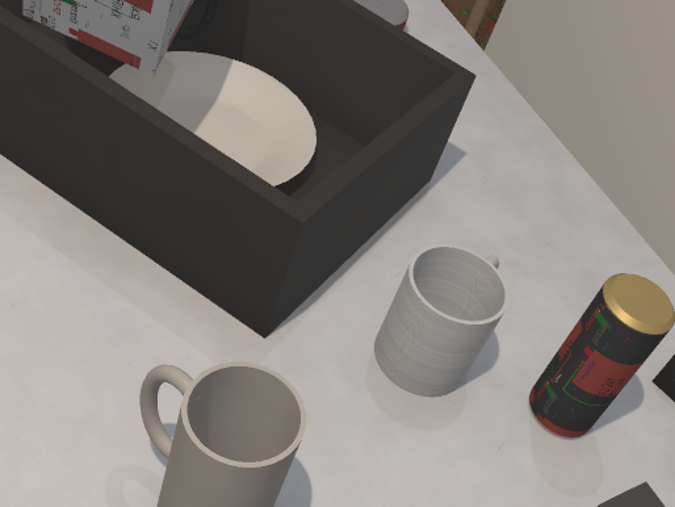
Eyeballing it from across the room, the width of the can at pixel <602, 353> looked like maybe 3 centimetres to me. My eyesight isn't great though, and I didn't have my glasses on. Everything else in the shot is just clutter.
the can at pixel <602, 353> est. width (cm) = 5
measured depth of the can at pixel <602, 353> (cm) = 62
